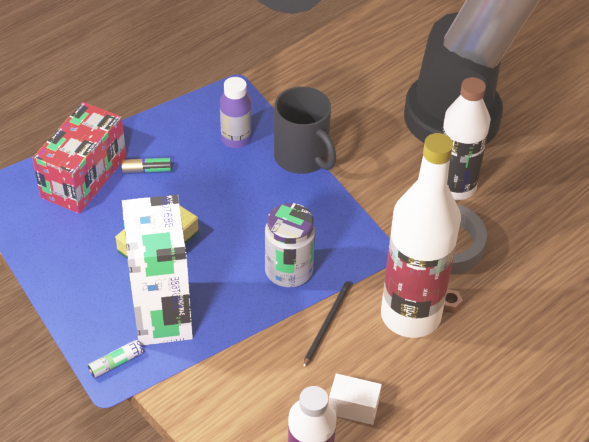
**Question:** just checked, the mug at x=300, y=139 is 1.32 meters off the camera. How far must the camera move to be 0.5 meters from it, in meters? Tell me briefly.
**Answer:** Going by the figure you gave, it's 0.82 meters.

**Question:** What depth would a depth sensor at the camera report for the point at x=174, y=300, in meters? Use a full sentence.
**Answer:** The point at x=174, y=300 has a depth from the camera of 1.15 meters.

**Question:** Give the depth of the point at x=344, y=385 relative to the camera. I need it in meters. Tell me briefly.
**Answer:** The depth at the point at x=344, y=385 is 1.14 meters.

